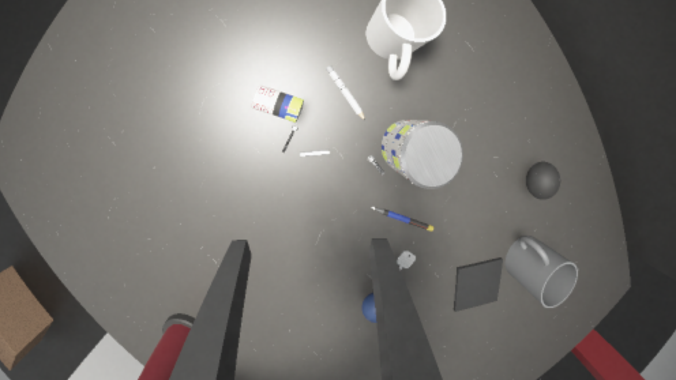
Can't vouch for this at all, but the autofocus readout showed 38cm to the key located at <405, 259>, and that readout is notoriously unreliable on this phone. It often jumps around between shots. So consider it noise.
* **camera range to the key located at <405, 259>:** 45.8cm.
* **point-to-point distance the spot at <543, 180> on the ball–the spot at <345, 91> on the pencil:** 32.1cm.
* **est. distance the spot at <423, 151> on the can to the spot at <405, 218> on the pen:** 15cm.
